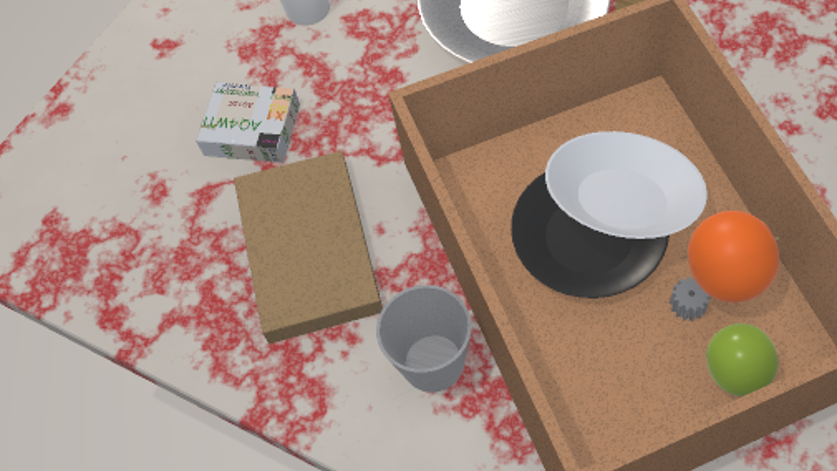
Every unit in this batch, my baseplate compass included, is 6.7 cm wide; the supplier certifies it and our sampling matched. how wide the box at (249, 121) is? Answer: 9.1 cm
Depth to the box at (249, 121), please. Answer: 101.7 cm
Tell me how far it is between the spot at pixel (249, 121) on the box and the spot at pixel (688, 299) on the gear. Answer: 47.6 cm
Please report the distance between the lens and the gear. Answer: 91.5 cm
